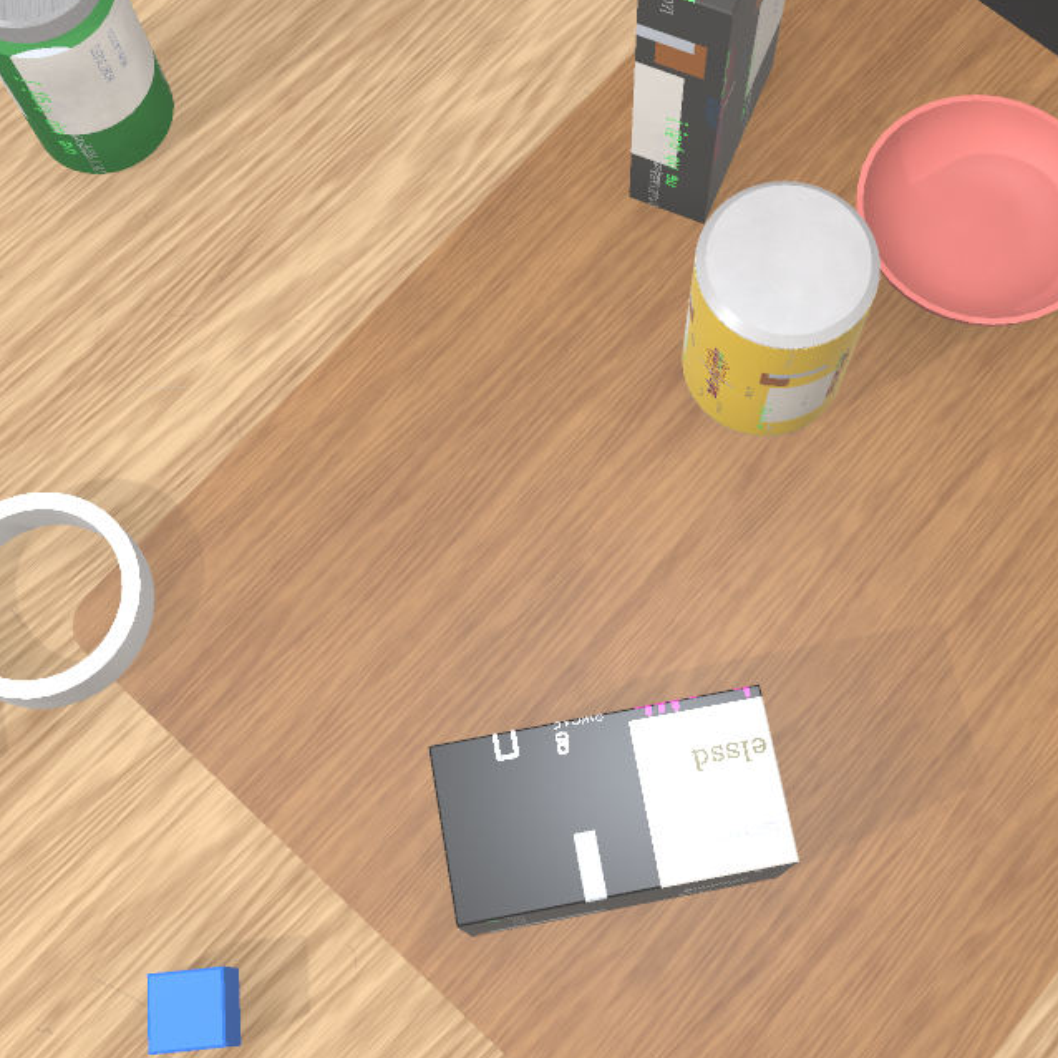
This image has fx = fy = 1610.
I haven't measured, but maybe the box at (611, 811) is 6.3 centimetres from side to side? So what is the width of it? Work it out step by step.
Distance ≈ 61.0 cm
Edges: (594, 715), (630, 905)
Span in pixels = √((630 - 594)² + (905 - 715)²) = 193 px
Real span = distance · span in pixels / focal length = 61.0 · 193 / 1610 = 7.3 cm
